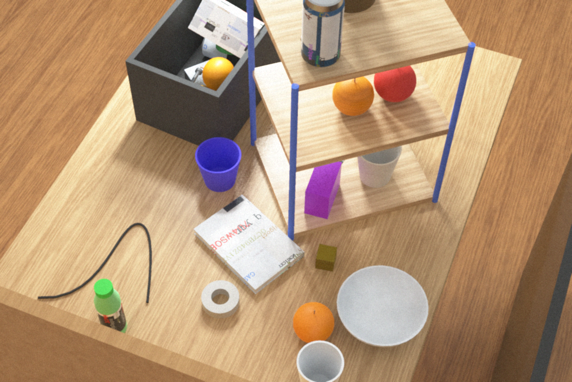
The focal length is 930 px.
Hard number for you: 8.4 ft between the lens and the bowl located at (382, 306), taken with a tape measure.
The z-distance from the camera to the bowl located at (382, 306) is 8.4 ft.
